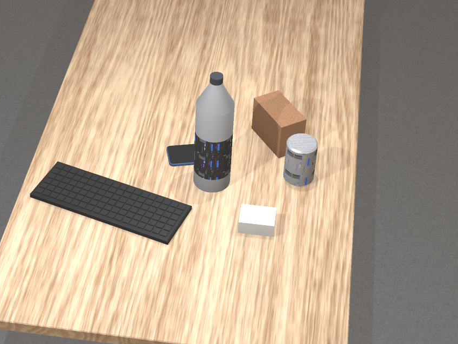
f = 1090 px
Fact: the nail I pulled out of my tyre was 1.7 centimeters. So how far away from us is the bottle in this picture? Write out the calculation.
Actual size ~ 8.5 cm
Edge pixels: (195, 131), (232, 133)
Size in pixels = sqrt((232 - 195)**2 + (133 - 131)**2) = 37 px
Depth = focal length * actual size / size in pixels = 1090 * 8.5 / 37 = 250.4 cm
